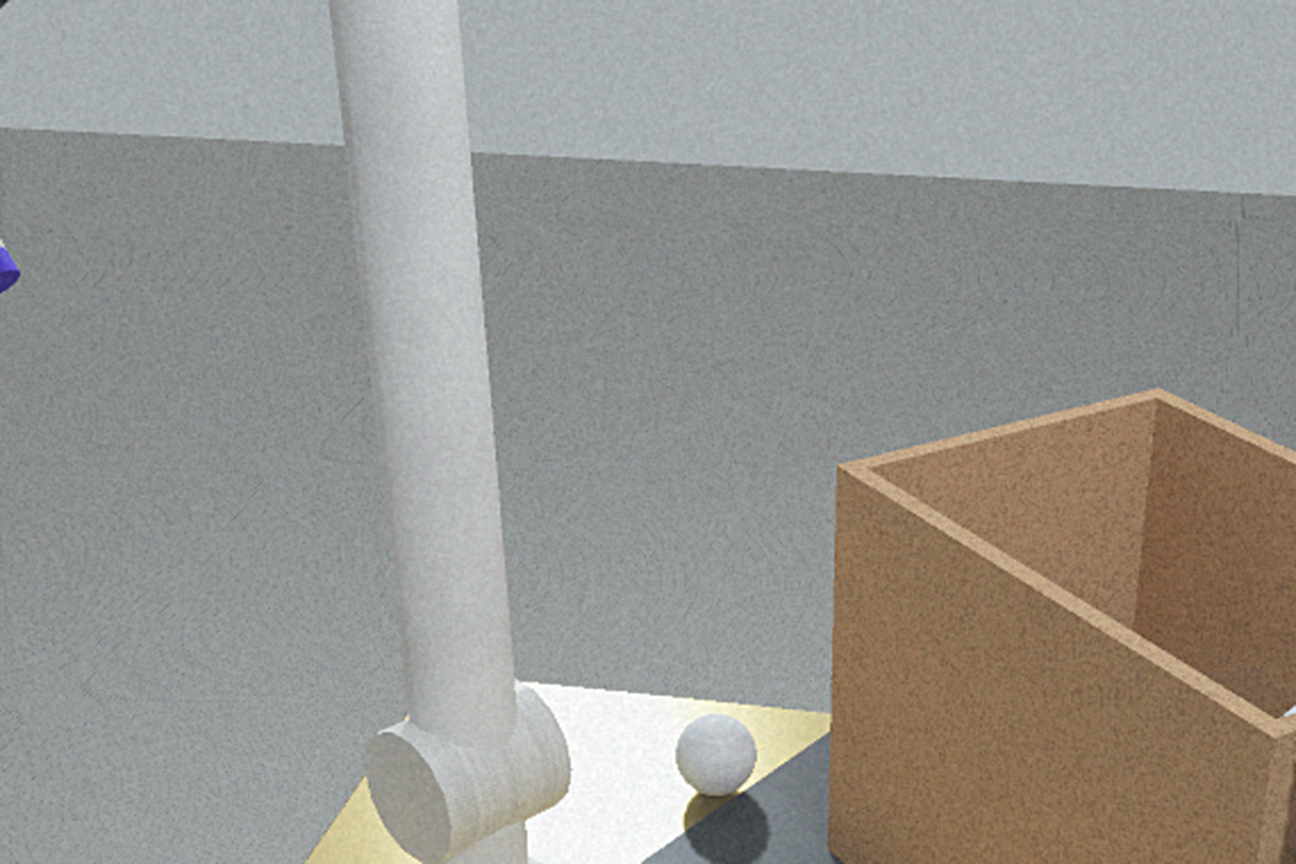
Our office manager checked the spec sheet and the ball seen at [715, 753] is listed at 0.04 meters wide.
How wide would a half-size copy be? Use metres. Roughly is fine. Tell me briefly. That would be 0.02 meters.
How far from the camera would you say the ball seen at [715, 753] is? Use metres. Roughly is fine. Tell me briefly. 1.05 meters from the camera.
